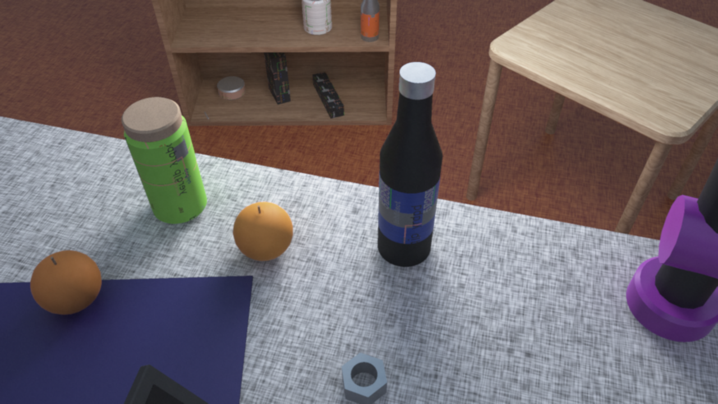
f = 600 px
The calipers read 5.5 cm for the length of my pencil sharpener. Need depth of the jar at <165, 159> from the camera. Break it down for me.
True size ≈ 14.5 cm
Edge pixels: (143, 99), (189, 220)
Size in pixels = √((189 - 143)² + (220 - 99)²) = 129 px
Distance from the camera = focal length · true size / size in pixels = 600 · 14.5 / 129 = 67.4 cm
